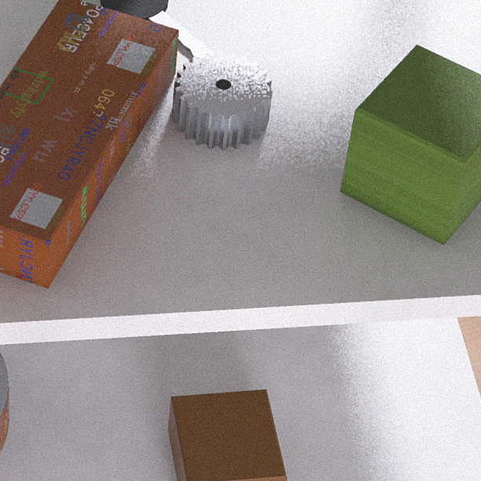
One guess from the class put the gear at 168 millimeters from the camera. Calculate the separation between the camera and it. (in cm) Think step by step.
Real size ≈ 3.6 cm
Endpoints: (173, 97), (270, 104)
Size in pixels = sqrt((270 - 173)^2 + (104 - 97)^2) = 97 px
Focal length ≈ 1860 px
Depth = focal length * real size / size in pixels = 1860 * 3.6 / 97 = 69.0 cm
